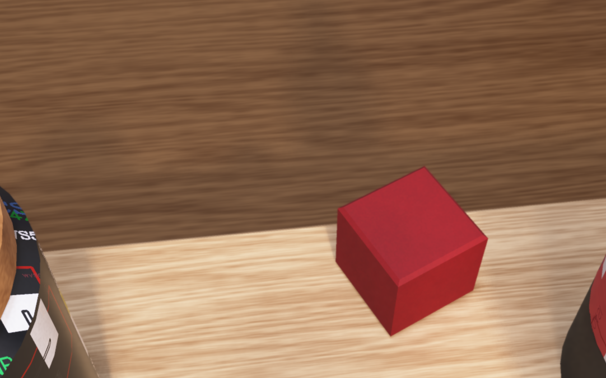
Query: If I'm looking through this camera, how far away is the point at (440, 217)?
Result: 29.3 cm
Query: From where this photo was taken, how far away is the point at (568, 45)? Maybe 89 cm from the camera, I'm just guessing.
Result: 135.7 cm
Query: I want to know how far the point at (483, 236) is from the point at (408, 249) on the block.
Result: 2.6 cm
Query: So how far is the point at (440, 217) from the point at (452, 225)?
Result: 0.5 cm
